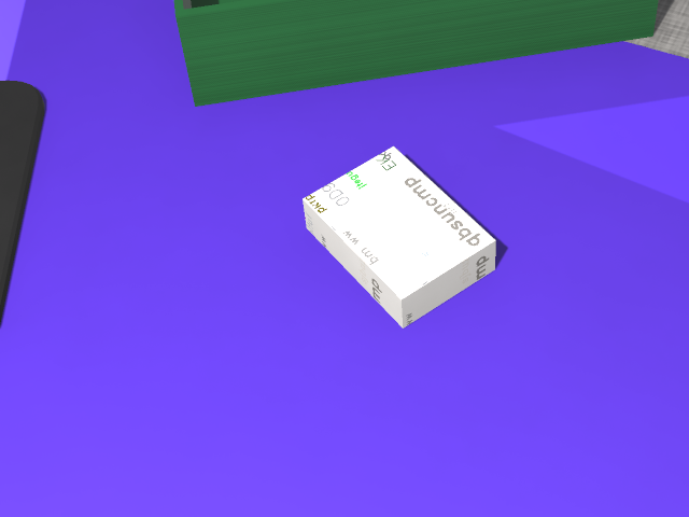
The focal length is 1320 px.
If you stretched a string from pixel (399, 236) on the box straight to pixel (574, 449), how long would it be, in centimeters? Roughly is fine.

15

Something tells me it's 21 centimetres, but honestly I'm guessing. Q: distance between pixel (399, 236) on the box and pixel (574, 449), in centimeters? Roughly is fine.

15

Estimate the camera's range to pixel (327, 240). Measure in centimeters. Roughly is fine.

76

